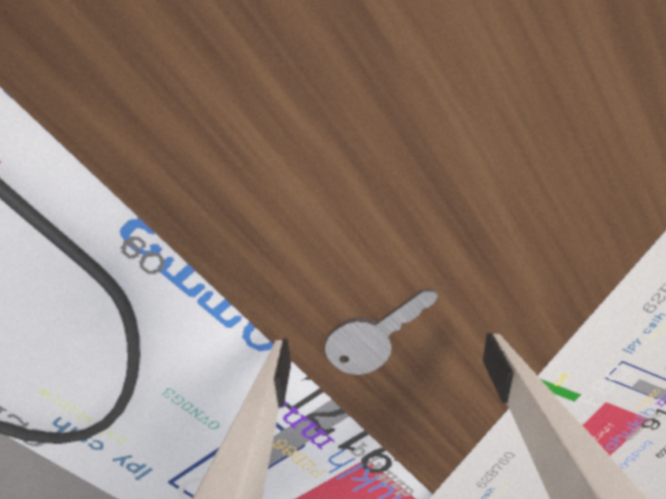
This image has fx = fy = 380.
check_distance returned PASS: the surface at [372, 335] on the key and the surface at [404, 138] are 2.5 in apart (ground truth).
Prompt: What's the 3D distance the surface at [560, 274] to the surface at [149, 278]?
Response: In the real scene, the surface at [560, 274] and the surface at [149, 278] are separated by 5.2 in, point to point.

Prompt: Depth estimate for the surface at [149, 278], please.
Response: The camera is separated from the surface at [149, 278] by 4.9 in.

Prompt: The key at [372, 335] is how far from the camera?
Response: The range from the camera to the key at [372, 335] is 5 in.

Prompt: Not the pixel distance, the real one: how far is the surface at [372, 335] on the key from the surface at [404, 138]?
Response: The Euclidean distance from the surface at [372, 335] on the key to the surface at [404, 138] measures 2.5 in.

